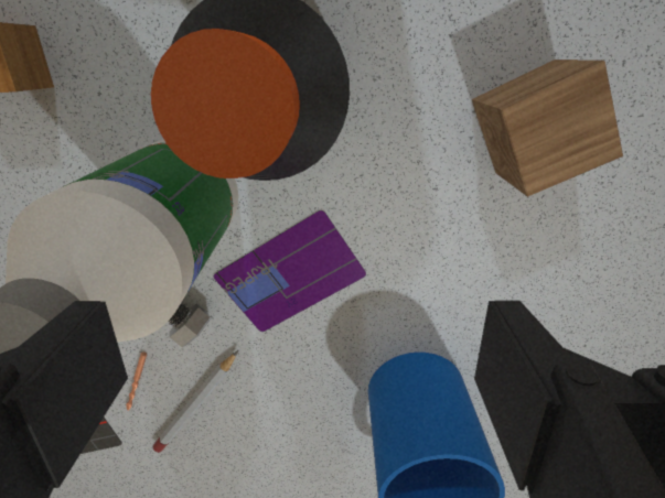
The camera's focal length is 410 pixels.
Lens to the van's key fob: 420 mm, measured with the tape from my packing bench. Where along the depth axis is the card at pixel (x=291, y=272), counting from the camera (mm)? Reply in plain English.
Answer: The distance from the camera to the card at pixel (x=291, y=272) is 267 mm.
